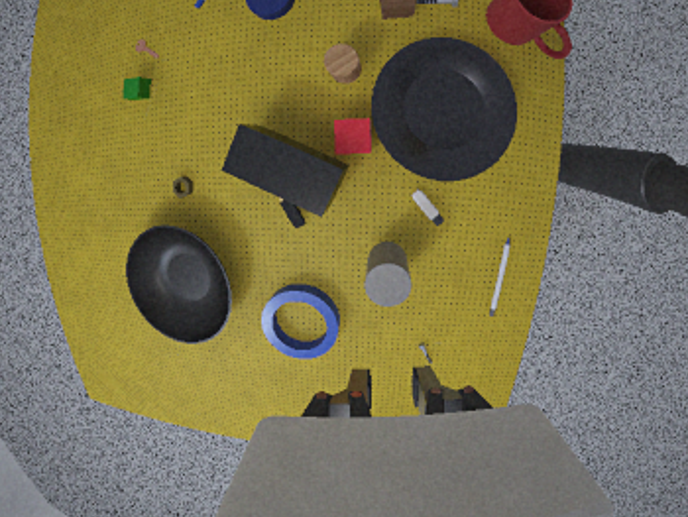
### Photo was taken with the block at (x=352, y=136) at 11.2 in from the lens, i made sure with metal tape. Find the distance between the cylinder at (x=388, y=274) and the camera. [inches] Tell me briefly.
The camera depth at the cylinder at (x=388, y=274) is 11.2 in.

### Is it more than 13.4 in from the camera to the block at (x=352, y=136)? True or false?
false

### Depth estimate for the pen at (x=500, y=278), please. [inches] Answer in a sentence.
The distance from the camera to the pen at (x=500, y=278) is 13.2 in.

